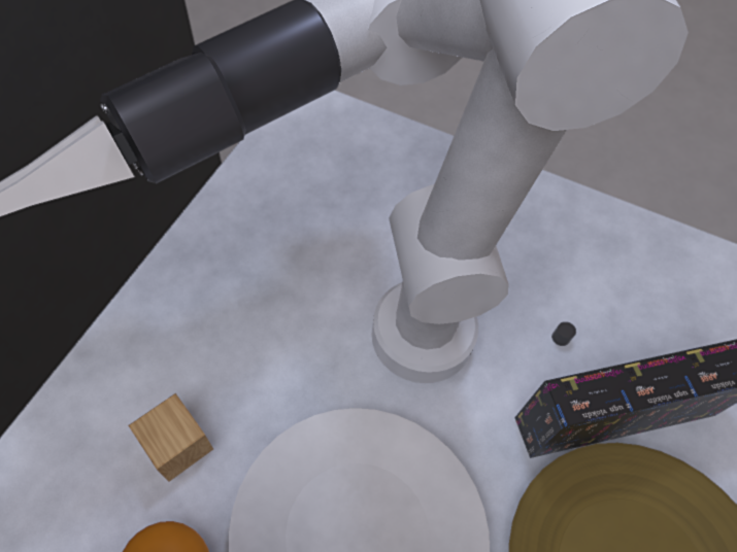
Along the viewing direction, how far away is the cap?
23 inches

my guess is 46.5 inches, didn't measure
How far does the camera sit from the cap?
23 inches

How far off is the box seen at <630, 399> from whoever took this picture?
18.7 inches

